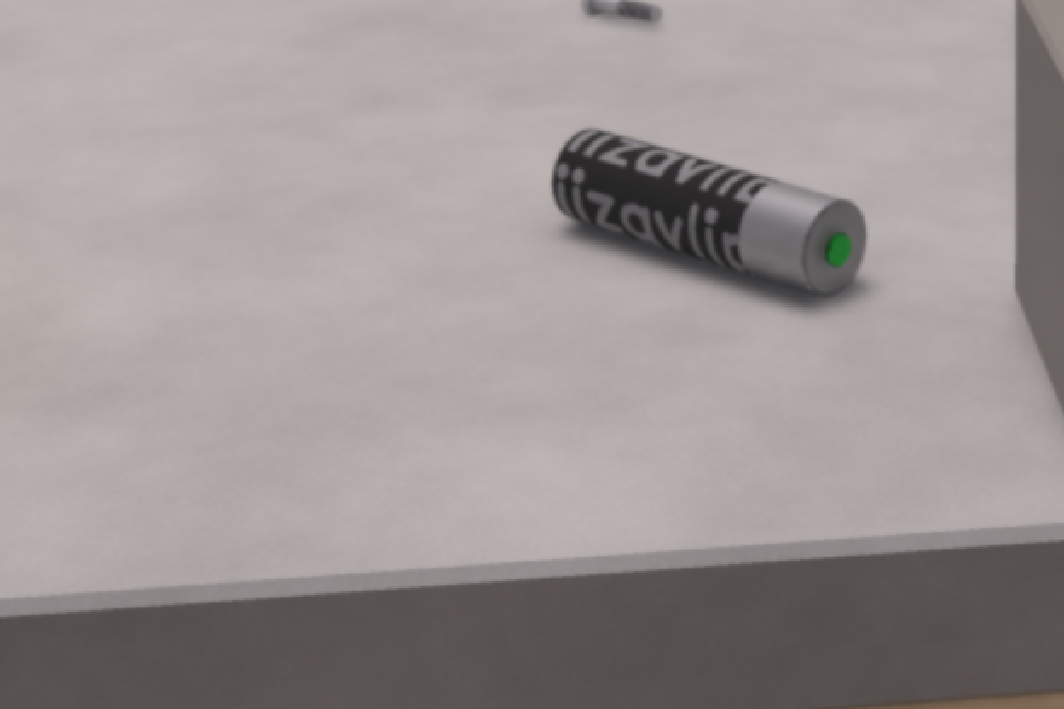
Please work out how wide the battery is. Close to 1.8 cm.
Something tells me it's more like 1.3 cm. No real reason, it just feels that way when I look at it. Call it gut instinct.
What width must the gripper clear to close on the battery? roughly 1.8 cm
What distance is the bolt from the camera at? Looks like 70 cm.
